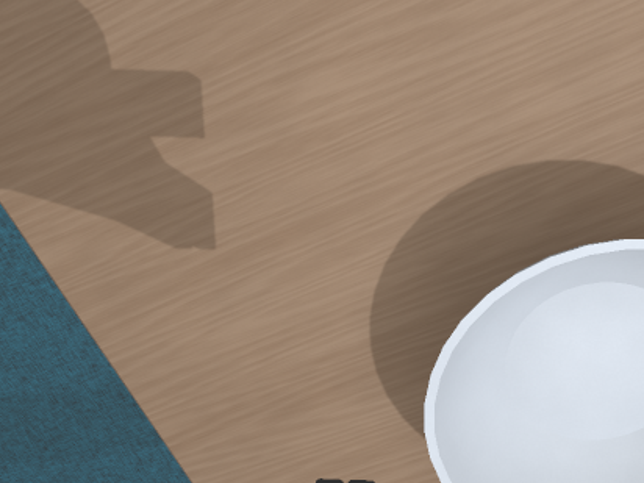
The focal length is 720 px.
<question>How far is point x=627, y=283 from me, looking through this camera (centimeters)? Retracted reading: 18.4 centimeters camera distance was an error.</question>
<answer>21.9</answer>
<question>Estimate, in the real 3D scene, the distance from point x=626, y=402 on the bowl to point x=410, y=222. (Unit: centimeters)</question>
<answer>9.8</answer>
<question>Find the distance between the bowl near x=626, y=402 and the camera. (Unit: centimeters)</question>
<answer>23.7</answer>
